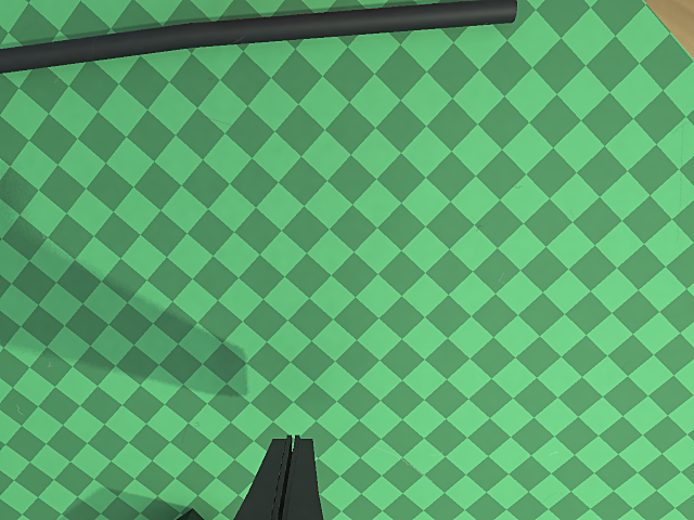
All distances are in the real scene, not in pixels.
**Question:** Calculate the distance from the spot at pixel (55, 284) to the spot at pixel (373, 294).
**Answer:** about 0.079 m

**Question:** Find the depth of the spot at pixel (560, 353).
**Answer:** about 0.114 m

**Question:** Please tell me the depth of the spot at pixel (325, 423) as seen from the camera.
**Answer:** about 0.12 m

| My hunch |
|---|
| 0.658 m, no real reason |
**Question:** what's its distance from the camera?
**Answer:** about 0.12 m

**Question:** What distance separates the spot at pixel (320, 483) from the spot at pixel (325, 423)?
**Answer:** about 0.019 m

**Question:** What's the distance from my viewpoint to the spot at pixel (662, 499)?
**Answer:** about 0.123 m

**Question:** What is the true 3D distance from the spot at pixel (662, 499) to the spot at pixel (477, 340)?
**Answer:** about 0.07 m

